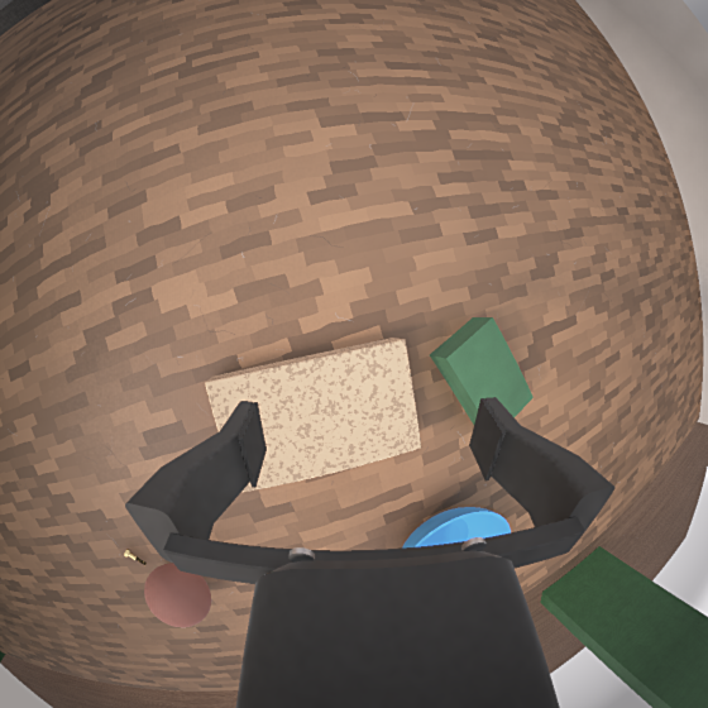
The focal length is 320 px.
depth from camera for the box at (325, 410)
about 21.6 cm
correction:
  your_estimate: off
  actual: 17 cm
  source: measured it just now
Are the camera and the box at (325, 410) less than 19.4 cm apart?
yes
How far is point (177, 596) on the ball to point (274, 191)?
about 26.7 cm
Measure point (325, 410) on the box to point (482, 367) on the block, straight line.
about 10 cm
